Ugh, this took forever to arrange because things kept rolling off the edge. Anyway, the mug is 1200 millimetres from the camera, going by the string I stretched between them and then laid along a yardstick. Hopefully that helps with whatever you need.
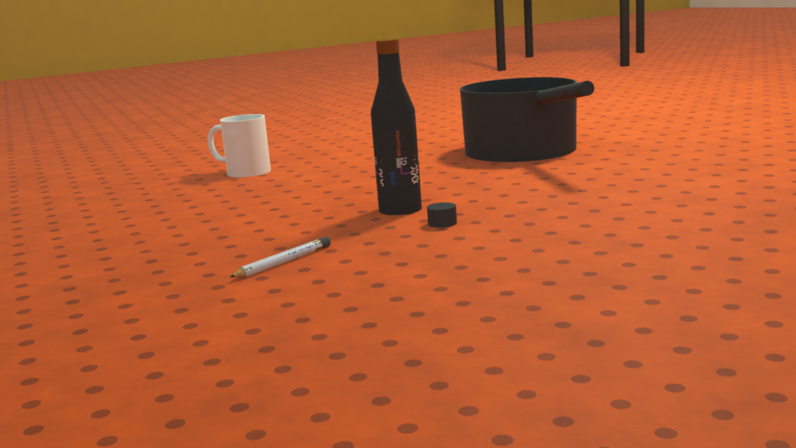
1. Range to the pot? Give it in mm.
Roughly 1154 millimetres
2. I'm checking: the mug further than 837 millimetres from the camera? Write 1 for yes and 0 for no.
1
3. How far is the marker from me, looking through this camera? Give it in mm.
Roughly 816 millimetres
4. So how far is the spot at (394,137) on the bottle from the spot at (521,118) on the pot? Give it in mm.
Roughly 278 millimetres
